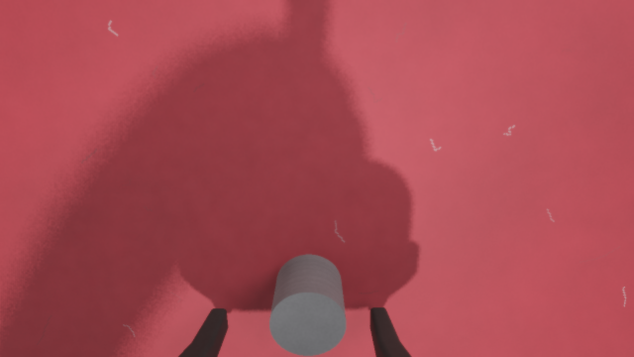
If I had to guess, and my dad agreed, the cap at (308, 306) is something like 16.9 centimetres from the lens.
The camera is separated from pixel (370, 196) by 14.4 centimetres.
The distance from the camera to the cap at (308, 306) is 12.8 centimetres.
